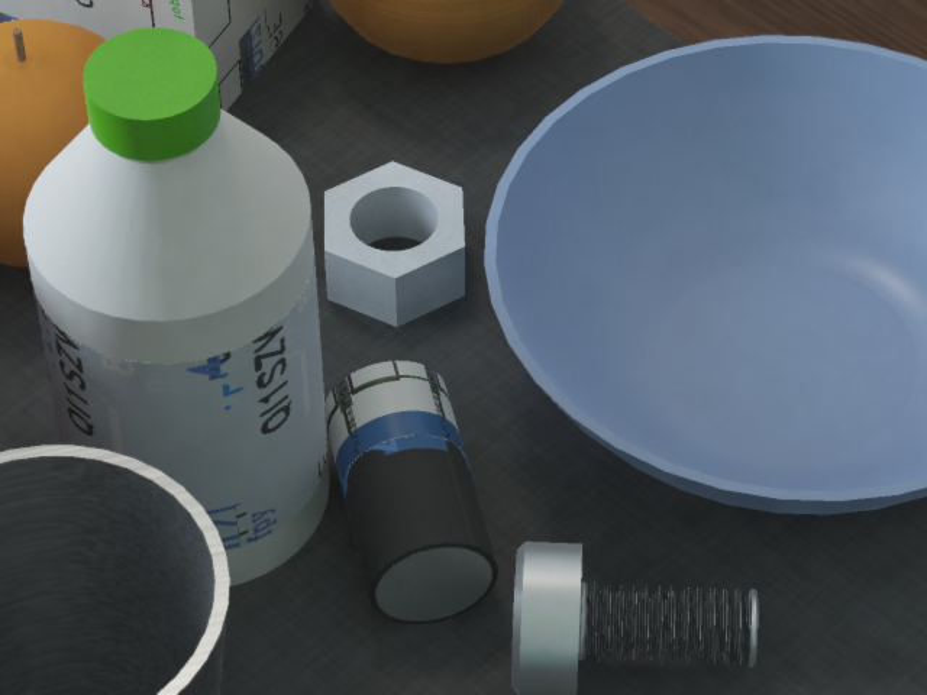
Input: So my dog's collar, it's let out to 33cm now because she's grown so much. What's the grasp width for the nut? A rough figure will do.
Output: 4cm
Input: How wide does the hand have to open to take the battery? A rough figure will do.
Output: 3cm
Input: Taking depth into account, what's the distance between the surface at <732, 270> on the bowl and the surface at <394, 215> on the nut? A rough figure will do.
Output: 10cm
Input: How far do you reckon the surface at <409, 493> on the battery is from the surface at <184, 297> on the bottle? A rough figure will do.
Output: 9cm
